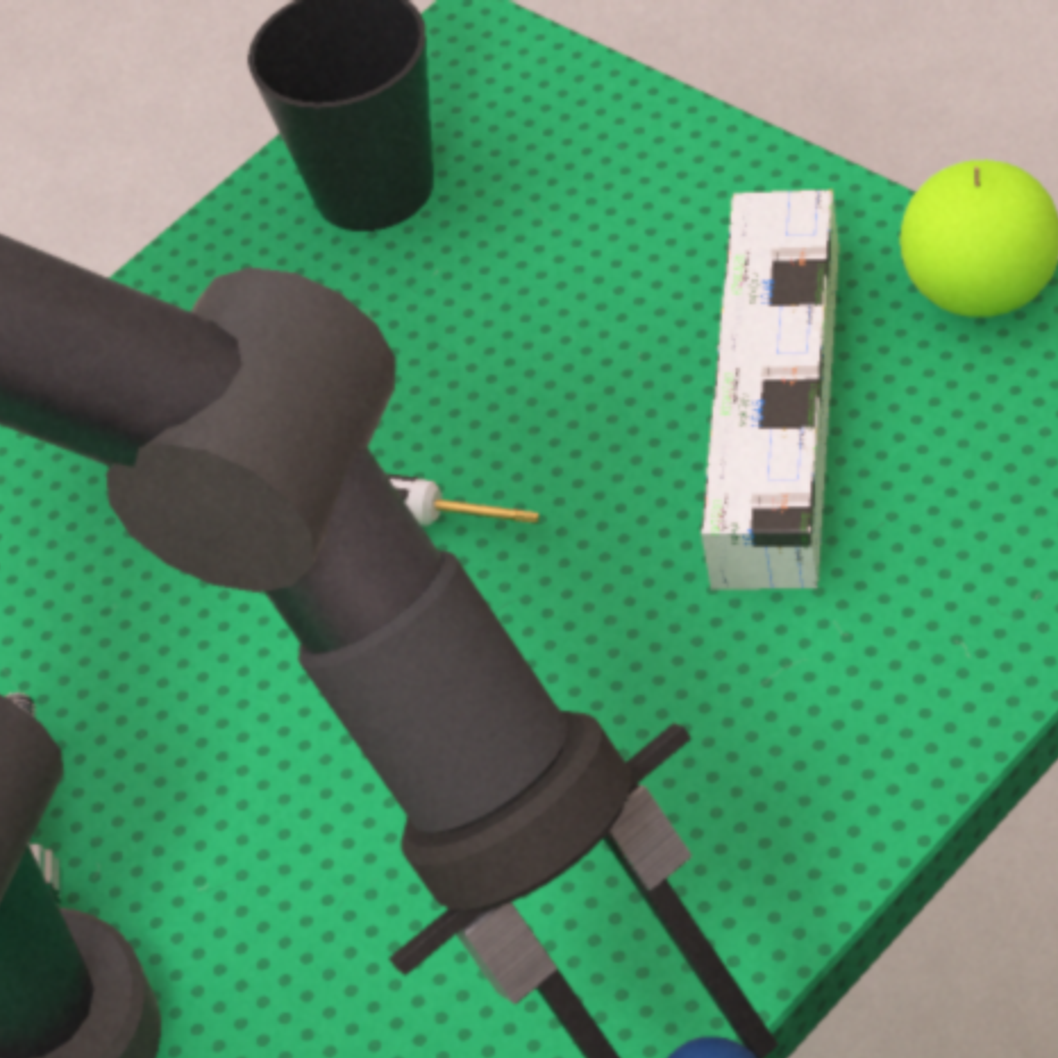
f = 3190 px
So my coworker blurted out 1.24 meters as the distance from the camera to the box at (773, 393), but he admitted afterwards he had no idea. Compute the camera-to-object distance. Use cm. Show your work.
Real size ≈ 4.8 cm
Opposite edges: (715, 386), (826, 393)
Apparent size = √((826 − 715)² + (393 − 386)²) = 111 px
Distance = focal length × real size ÷ apparent size = 3190 × 4.8 ÷ 111 = 137.9 cm
